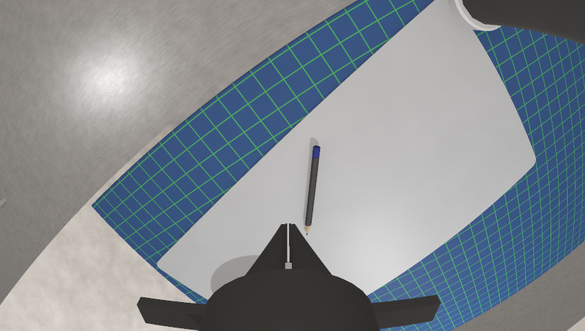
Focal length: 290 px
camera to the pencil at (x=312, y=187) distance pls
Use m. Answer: 0.373 m
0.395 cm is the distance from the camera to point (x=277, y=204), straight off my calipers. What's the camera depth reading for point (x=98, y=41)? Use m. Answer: 0.989 m
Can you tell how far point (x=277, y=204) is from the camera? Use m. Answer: That 0.395 cm doesn't fit this picture. I'd estimate 0.395 m.
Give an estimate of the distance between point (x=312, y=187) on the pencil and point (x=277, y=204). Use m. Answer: 0.056 m
